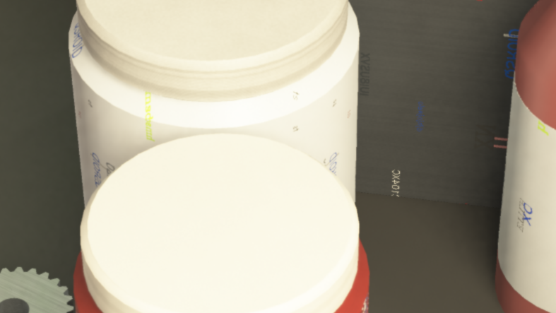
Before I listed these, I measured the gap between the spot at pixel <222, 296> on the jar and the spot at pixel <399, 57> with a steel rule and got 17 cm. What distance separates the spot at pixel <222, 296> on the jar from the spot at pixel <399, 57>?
It comes to 17 cm.

